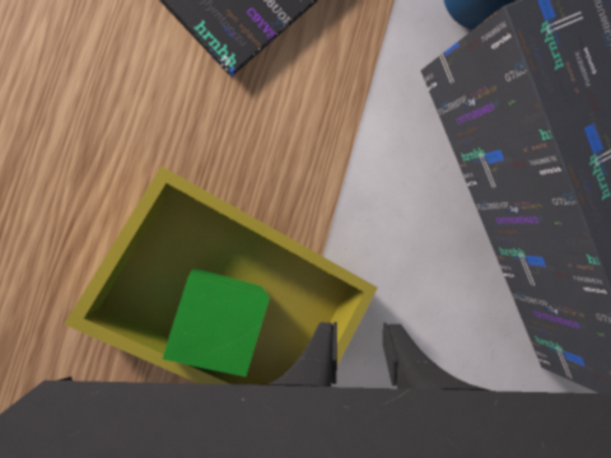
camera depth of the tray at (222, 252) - 0.247 meters
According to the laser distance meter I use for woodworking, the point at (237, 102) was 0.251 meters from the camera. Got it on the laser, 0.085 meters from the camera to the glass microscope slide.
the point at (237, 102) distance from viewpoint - 0.251 meters
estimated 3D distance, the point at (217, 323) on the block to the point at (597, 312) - 0.208 meters
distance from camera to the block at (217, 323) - 0.206 meters
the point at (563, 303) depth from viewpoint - 0.244 meters
